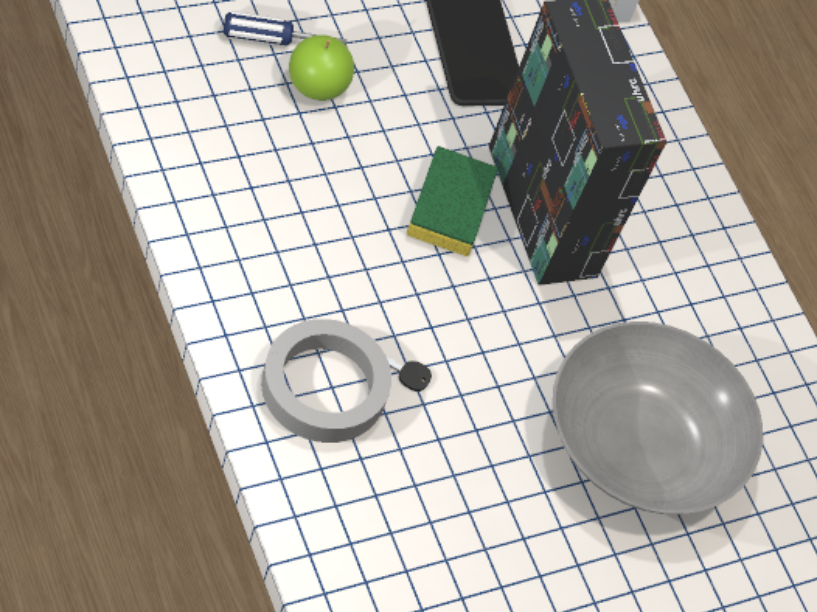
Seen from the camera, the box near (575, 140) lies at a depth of 1.59 metres.
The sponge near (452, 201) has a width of 0.06 metres.
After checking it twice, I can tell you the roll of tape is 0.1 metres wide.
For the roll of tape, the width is 0.1 metres.
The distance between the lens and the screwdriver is 1.69 metres.
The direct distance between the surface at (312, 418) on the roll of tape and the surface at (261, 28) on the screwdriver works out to 0.4 metres.
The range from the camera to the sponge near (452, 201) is 1.64 metres.
